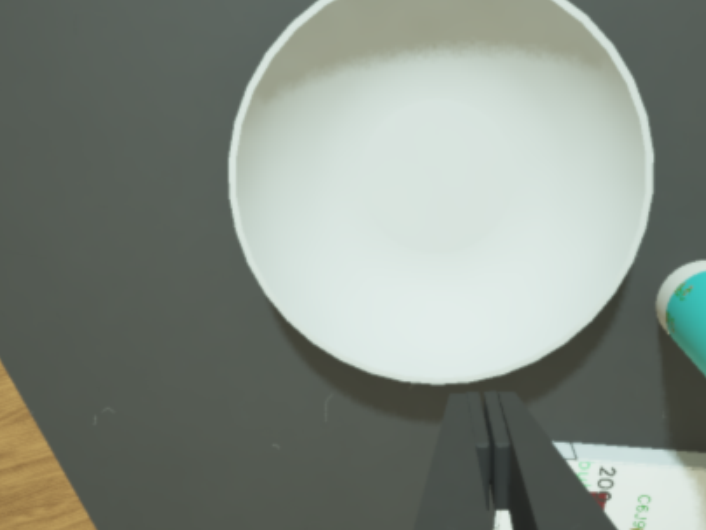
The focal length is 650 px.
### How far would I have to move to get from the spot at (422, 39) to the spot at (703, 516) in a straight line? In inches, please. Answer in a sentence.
That's roughly 11.8 inches.

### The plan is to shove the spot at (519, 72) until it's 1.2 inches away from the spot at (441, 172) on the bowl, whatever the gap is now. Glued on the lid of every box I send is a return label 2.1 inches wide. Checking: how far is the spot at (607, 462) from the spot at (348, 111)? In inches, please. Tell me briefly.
Roughly 9.2 inches in a straight line.

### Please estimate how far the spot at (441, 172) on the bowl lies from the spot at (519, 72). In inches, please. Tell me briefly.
approx 2.4 inches

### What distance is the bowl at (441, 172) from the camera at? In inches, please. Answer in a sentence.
It's about 12.8 inches away.

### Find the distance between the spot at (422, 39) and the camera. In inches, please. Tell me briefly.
11.8 inches from the camera.

